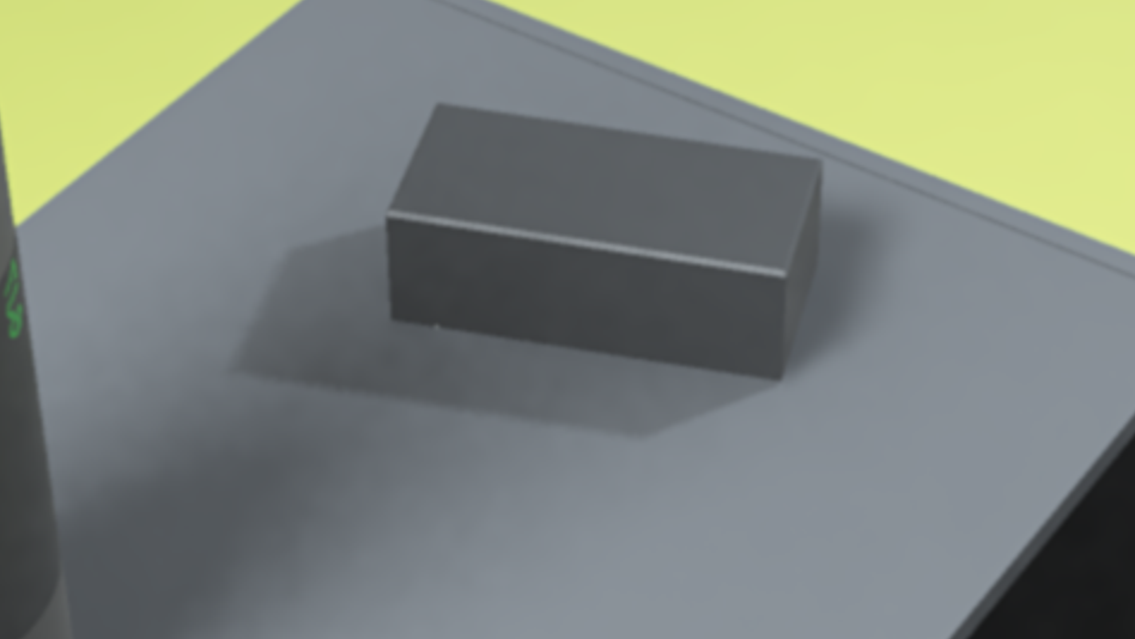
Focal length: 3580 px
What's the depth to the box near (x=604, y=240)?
~72.7 centimeters
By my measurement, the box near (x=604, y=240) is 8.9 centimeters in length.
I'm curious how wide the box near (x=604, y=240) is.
~4.8 centimeters
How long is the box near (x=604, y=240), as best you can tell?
8.9 centimeters
